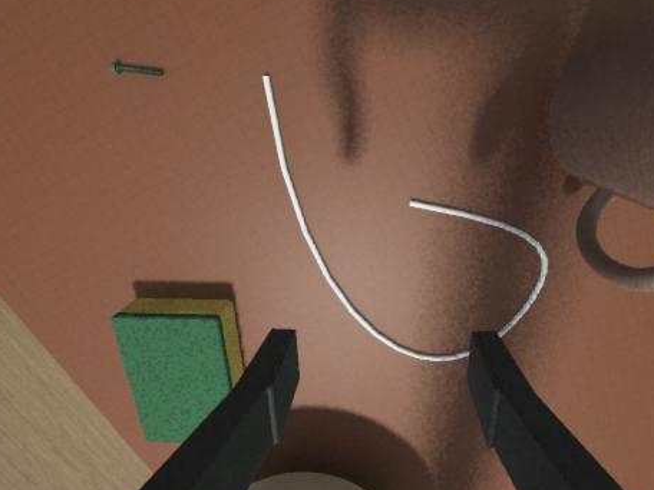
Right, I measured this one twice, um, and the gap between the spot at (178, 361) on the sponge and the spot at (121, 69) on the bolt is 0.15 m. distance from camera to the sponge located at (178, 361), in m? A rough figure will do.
0.21 m.
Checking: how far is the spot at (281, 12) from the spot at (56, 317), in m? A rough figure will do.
0.22 m.
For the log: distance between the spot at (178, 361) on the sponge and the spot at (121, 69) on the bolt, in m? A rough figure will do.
0.15 m.
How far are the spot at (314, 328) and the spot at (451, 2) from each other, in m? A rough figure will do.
0.18 m.
